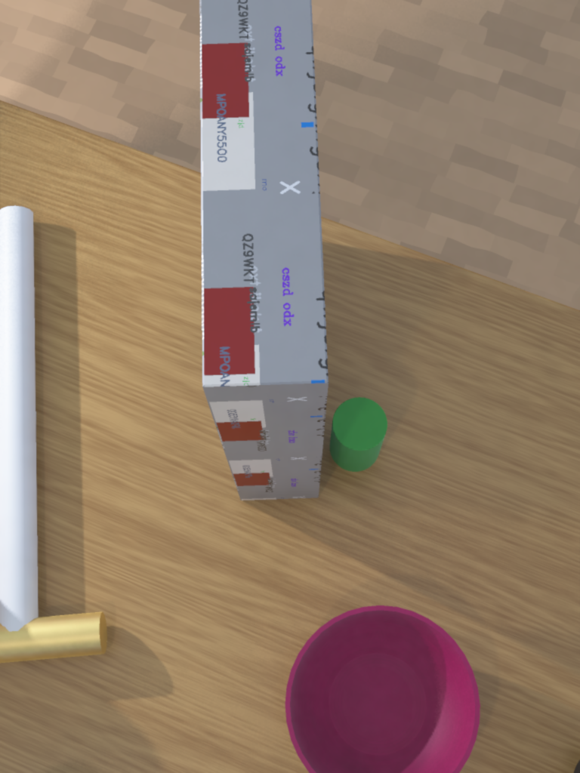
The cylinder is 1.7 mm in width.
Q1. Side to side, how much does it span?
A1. I think there's been a mix-up: it looks like 33 mm, not 1.7 mm.

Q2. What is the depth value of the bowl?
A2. about 652 mm

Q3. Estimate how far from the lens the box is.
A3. about 445 mm

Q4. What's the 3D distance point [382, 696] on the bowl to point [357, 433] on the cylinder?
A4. about 173 mm

